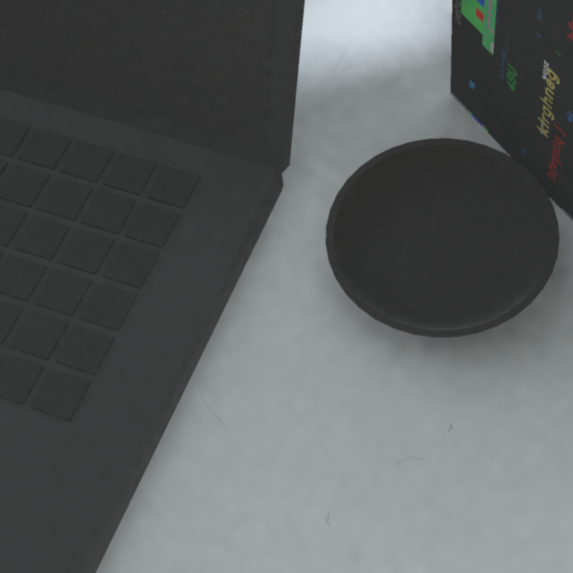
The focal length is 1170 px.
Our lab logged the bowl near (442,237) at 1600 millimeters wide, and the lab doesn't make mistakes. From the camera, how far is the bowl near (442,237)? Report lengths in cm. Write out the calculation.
1600 millimeters can't be right, so I'll go by the picture.
Real size: about 8.8 cm
Endpoints: (325, 237), (559, 237)
Size in the image = 559 - 325 = 234 px
Distance from the camera = focal length * real size / size in the image = 1170 * 8.8 / 234 = 44.0 cm
